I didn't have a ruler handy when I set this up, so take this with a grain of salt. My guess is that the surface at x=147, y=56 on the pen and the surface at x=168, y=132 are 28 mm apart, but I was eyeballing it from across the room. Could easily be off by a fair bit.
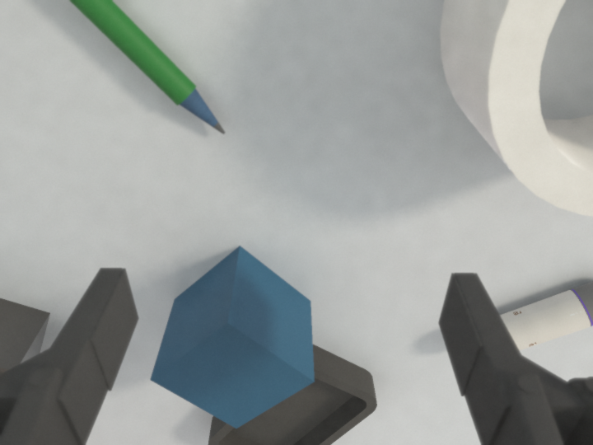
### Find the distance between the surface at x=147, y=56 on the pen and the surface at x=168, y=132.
32 mm

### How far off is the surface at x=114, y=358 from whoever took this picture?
132 mm

